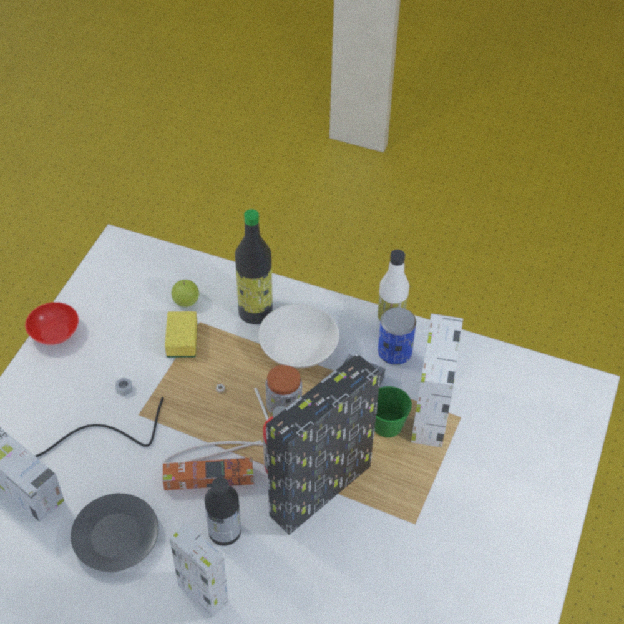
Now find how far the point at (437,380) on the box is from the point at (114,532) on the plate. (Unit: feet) 2.2
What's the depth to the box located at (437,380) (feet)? 6.6
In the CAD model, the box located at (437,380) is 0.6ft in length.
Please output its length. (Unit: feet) 0.6
